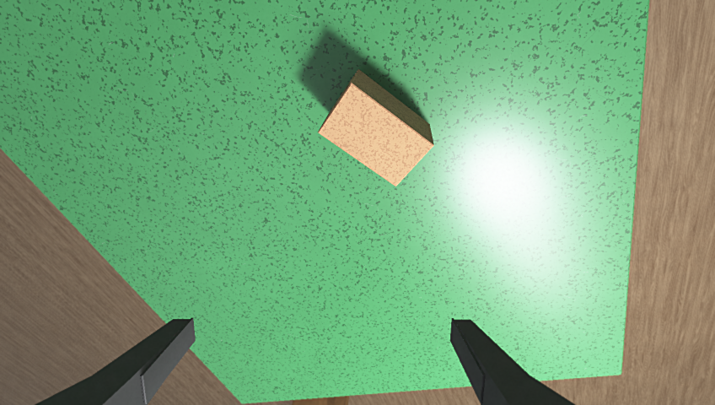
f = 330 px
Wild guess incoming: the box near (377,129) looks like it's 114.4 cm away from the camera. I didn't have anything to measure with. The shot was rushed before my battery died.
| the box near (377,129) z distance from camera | 26.7 cm |
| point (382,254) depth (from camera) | 40.4 cm |
